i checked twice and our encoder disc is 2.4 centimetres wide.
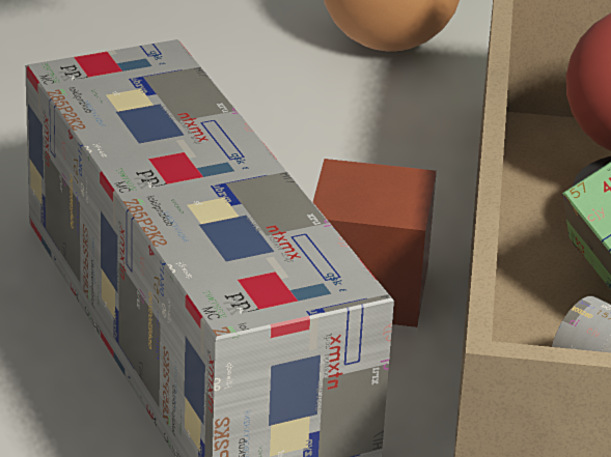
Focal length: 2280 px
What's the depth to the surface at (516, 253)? around 93.1 centimetres
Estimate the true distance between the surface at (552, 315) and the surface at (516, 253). around 4.5 centimetres
